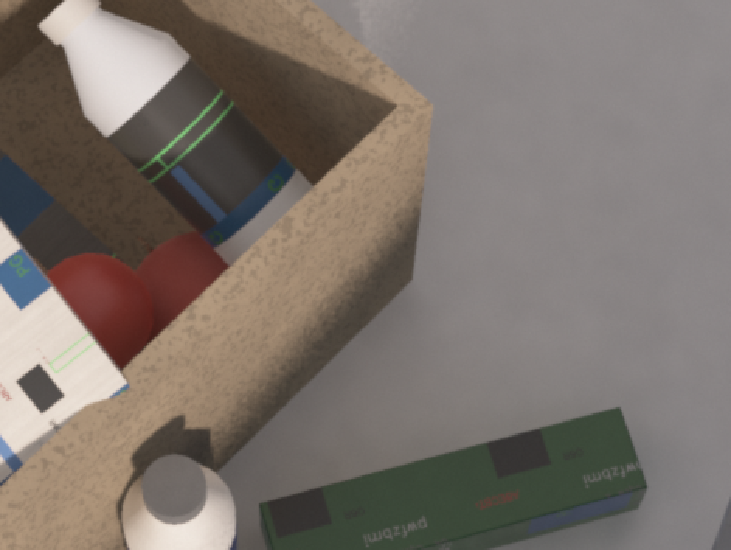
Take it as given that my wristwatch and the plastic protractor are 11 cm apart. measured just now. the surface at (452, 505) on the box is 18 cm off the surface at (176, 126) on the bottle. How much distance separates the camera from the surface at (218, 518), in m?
0.863
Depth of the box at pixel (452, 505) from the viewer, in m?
0.932
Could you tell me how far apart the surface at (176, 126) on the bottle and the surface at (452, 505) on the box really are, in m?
0.18
